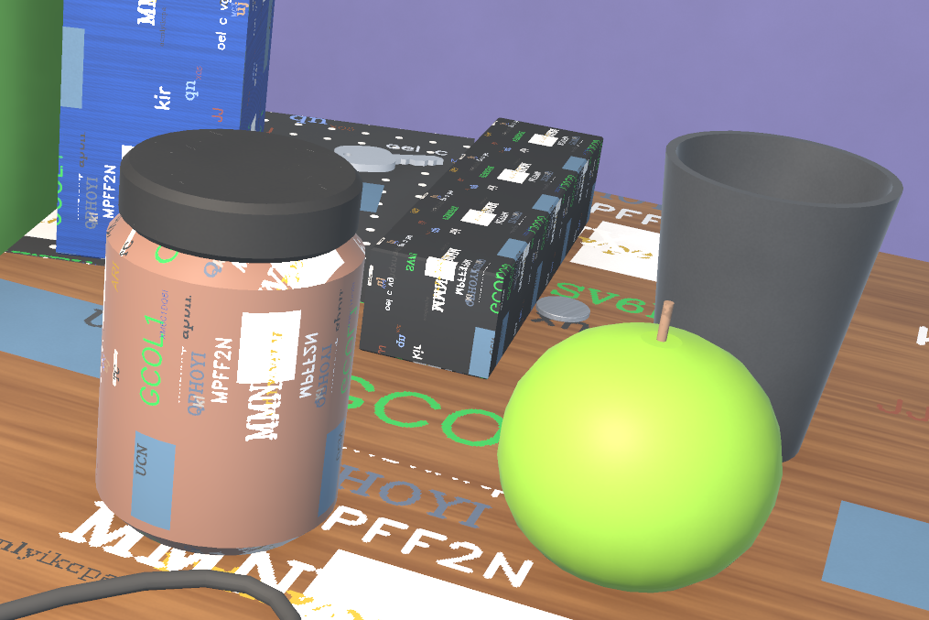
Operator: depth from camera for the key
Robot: 726mm
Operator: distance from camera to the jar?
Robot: 393mm
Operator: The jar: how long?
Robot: 110mm
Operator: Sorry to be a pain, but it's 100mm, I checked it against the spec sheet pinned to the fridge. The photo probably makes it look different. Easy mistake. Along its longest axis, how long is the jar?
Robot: 100mm
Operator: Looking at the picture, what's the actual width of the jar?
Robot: 58mm
